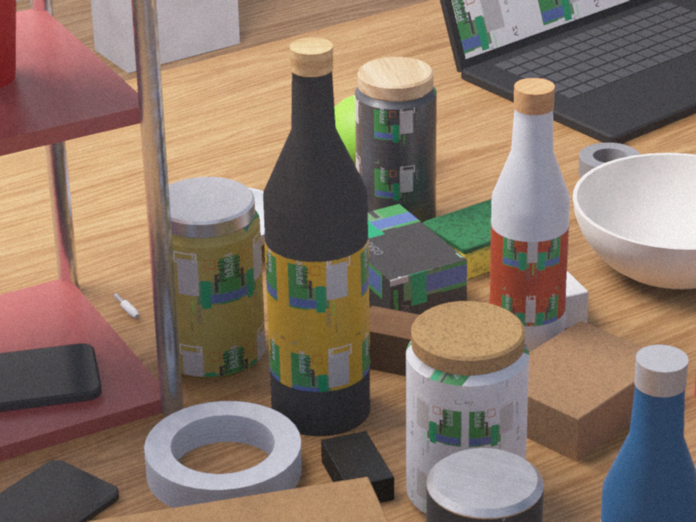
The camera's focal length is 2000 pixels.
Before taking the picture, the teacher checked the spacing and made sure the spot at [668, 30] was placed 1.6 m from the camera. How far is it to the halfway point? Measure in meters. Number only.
0.8

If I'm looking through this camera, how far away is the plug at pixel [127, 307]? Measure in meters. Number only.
1.24

